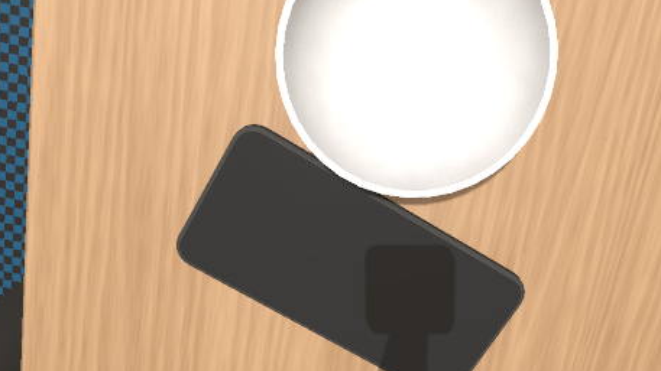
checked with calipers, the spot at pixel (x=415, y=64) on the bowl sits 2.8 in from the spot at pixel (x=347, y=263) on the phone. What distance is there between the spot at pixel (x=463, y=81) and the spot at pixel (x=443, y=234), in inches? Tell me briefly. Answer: 2 in
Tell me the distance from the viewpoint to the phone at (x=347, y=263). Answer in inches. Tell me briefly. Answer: That's 8.9 in.
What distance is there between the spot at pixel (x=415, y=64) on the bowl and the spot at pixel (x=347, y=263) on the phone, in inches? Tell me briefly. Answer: 2.8 in
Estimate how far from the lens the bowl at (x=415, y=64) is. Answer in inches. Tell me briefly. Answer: It's 8.3 in away.
